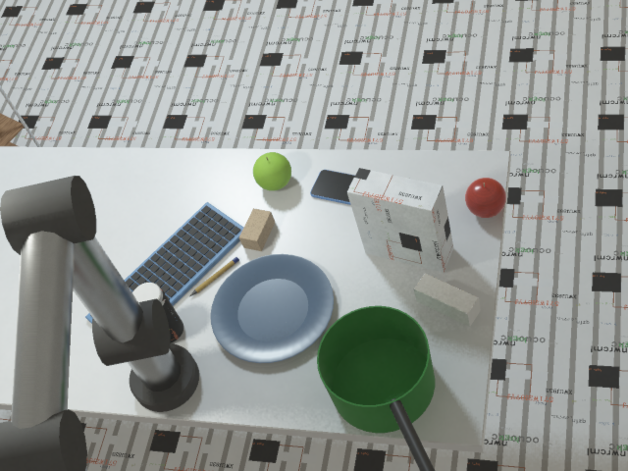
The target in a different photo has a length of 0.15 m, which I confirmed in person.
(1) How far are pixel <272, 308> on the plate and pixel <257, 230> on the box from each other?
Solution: Looks like 0.18 m.
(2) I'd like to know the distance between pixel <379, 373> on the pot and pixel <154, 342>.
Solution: Just about 0.42 m.
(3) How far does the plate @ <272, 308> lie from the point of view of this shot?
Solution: The camera is 2 m from the plate @ <272, 308>.
